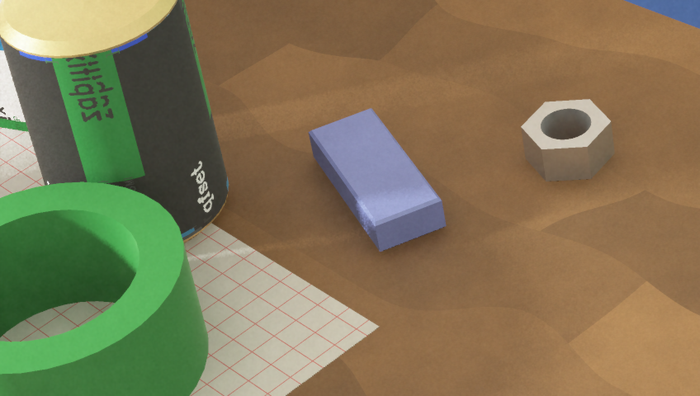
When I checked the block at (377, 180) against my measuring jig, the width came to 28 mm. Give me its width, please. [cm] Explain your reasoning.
True size = 2.8 cm (given)
No estimate is needed, so the answer is 2.8 cm.
